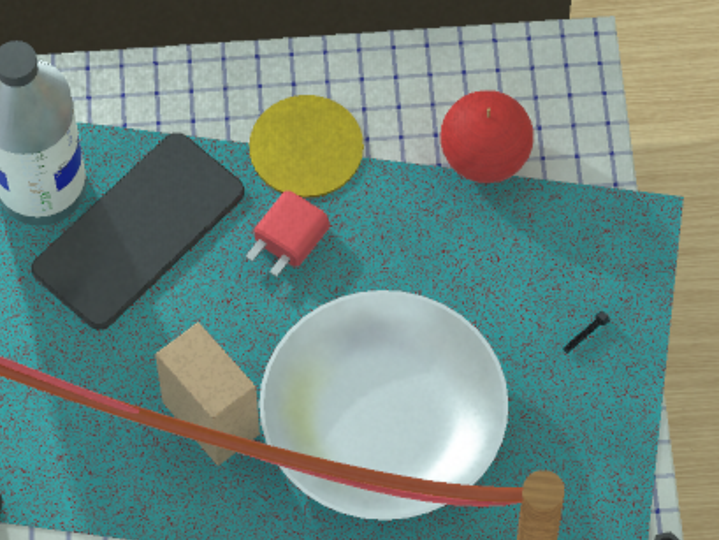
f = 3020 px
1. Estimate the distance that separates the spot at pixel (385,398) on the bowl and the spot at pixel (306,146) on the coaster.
Approximately 0.7 ft
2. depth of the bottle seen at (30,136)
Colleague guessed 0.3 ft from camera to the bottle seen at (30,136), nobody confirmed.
Approximately 7 ft
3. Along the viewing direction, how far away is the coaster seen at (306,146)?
Approximately 7.5 ft
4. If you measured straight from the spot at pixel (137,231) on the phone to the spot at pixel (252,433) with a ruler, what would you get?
Approximately 0.6 ft
